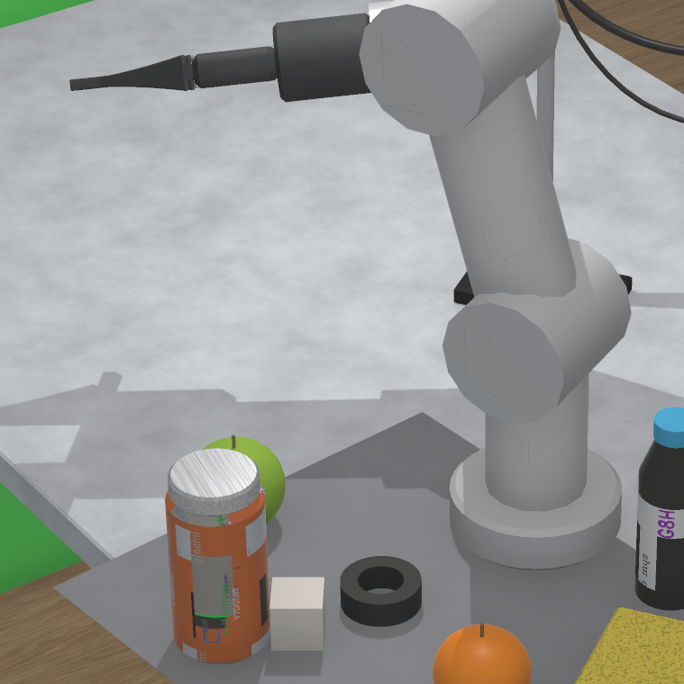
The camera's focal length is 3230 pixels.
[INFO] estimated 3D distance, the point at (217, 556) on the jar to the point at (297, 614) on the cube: 8 centimetres
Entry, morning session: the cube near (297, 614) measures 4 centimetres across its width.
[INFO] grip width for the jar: 7 centimetres
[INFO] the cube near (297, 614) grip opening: 4 centimetres
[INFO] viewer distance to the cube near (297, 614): 235 centimetres
